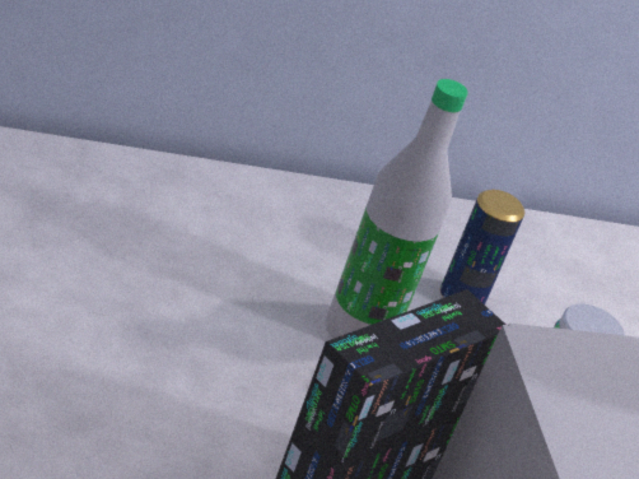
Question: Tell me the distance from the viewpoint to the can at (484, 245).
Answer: The scene depth at the can at (484, 245) is 60.9 inches.

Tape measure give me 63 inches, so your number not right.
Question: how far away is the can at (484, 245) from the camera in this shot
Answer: The scene depth at the can at (484, 245) is 63 inches.

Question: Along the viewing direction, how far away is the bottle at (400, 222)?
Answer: The distance from the camera to the bottle at (400, 222) is 57.1 inches.

